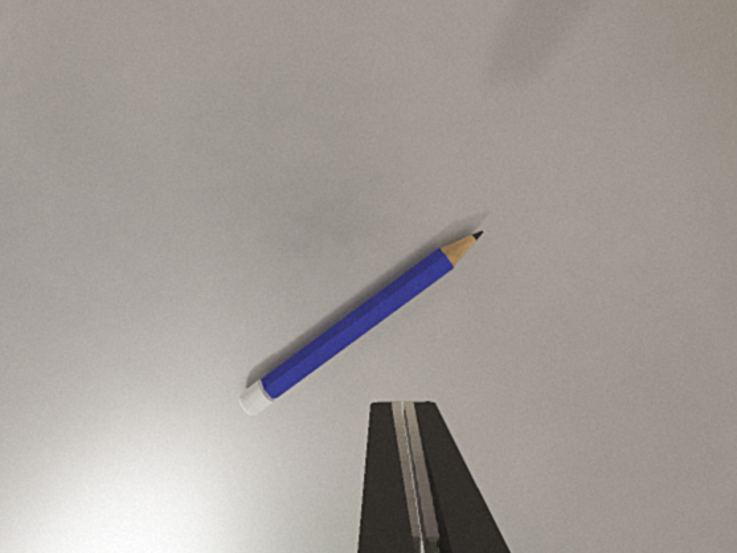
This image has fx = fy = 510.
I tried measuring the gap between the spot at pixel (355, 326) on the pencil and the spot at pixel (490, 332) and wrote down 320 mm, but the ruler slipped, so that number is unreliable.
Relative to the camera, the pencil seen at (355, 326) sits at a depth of 159 mm.
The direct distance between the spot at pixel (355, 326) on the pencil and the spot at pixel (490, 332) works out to 47 mm.
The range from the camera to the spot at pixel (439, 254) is 158 mm.
